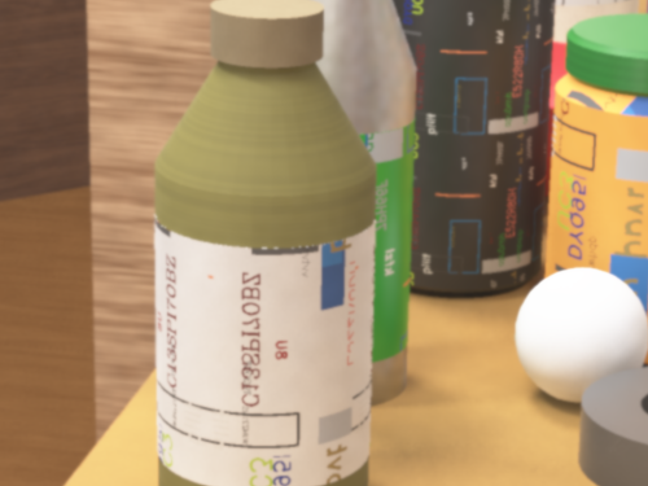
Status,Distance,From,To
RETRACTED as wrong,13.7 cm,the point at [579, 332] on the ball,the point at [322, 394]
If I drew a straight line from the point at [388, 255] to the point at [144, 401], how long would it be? 9.1 cm
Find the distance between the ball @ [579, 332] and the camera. 67.1 cm
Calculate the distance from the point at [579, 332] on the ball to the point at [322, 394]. 11.6 cm
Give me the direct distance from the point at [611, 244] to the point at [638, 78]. 5.5 cm
